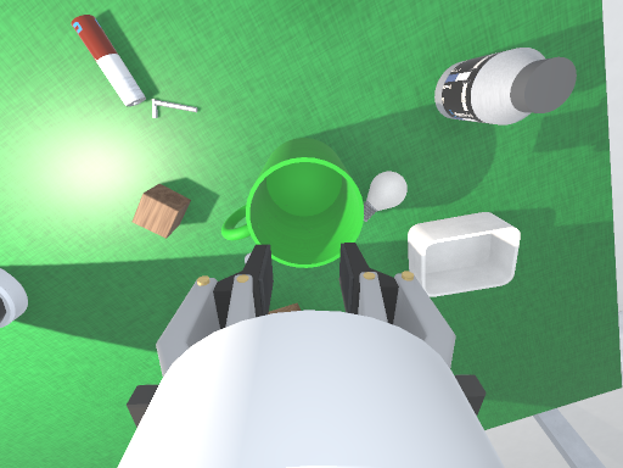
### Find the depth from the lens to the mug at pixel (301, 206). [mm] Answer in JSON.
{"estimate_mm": 303}

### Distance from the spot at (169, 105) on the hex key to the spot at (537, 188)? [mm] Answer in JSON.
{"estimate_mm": 388}

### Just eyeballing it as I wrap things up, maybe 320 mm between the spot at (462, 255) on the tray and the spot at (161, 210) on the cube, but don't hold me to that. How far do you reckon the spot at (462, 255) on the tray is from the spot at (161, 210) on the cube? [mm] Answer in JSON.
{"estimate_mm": 338}

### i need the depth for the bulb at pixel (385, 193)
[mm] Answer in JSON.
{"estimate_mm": 268}

